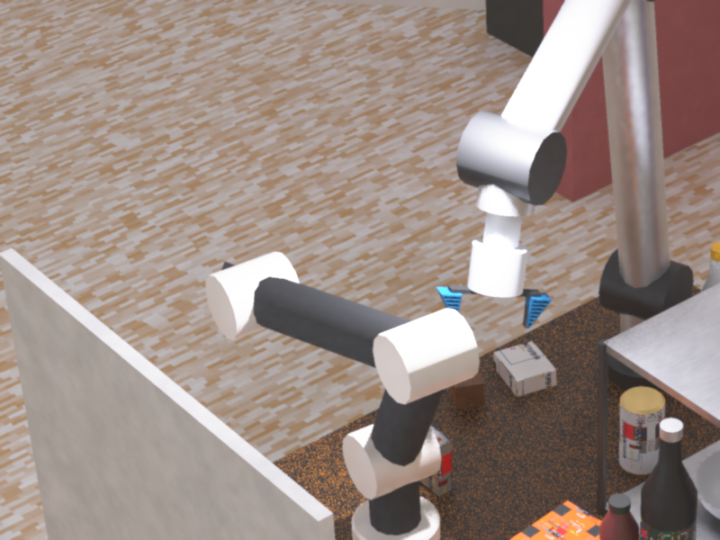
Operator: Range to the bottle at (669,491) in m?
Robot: about 2.94 meters
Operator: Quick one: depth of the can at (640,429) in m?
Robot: about 3.25 meters
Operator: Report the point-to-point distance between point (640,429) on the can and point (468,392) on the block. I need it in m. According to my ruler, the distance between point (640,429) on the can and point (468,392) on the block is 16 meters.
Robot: 16 meters can't be right. It looks like about 0.31 meters.
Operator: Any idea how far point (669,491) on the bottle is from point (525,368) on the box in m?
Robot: about 0.58 meters
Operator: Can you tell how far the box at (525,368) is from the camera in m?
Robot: about 3.49 meters
